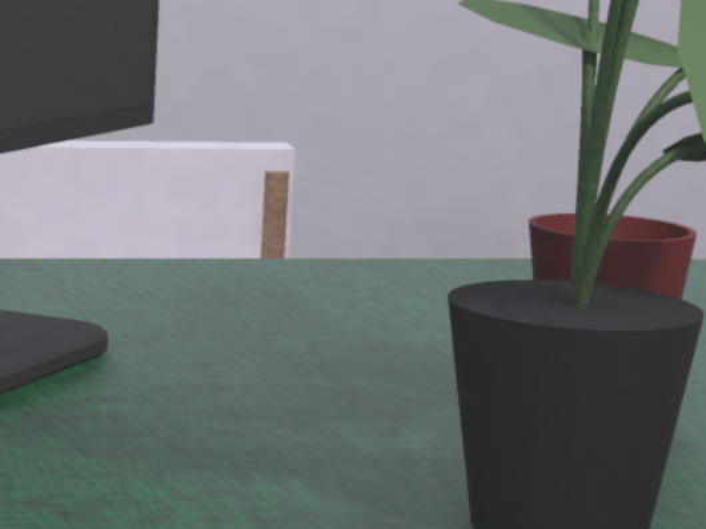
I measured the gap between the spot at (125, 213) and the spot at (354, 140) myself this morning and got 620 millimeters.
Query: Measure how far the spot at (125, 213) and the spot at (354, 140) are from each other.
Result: 620 millimeters
